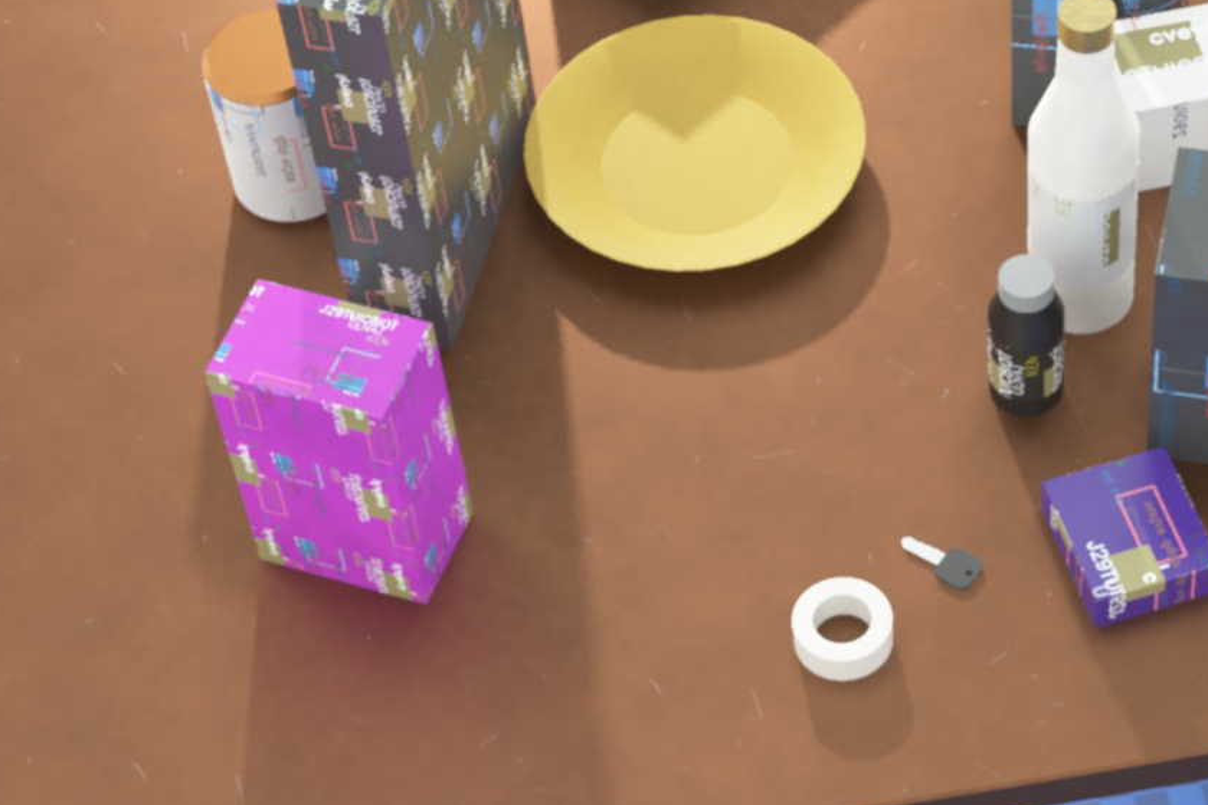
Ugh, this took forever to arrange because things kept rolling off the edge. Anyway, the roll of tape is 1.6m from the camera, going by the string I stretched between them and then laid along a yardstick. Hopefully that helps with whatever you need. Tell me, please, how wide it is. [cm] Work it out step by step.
Depth ≈ 160.0 cm (from the question)
Opposite edges: (794, 628), (891, 628)
Span in the image = 891 - 794 = 97 px
Focal length ≈ 3480 px
True span = depth × span in the image / focal length = 160.0 × 97 / 3480 = 4.5 cm
